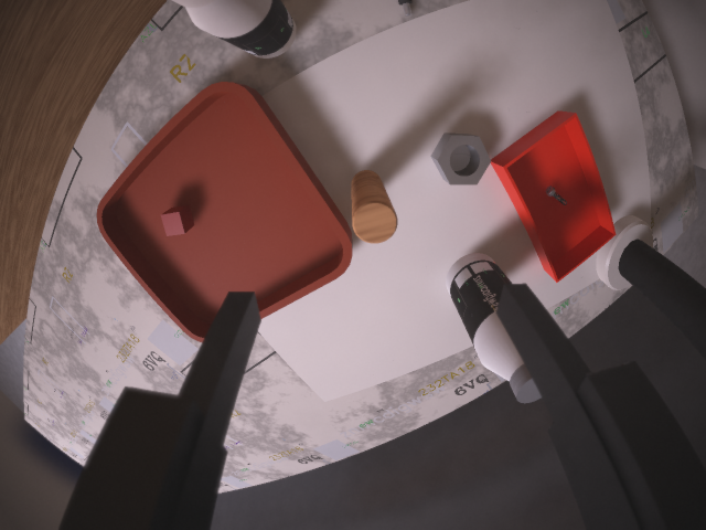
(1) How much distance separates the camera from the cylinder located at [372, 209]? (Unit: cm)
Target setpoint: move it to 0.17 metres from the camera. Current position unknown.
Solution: roughly 16.2 cm
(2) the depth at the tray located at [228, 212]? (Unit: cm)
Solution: roughly 25 cm
